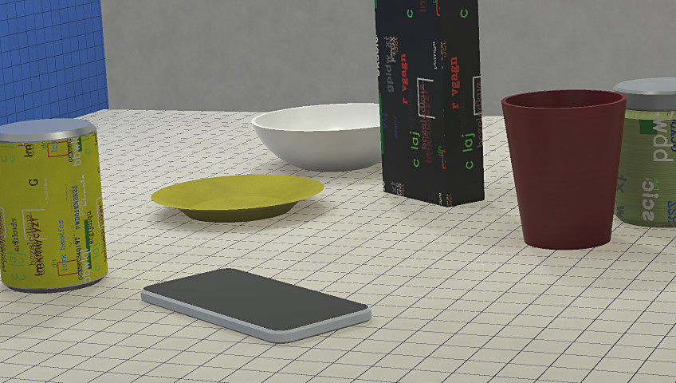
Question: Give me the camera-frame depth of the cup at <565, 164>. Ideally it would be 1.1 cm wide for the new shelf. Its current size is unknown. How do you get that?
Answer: Real size: about 7.4 cm
Edges: (512, 169), (618, 169)
Size in the image = 618 - 512 = 106 px
Focal length: about 1700 px
Distance from the camera = focal length * real size / size in the image = 1700 * 7.4 / 106 = 118.7 cm
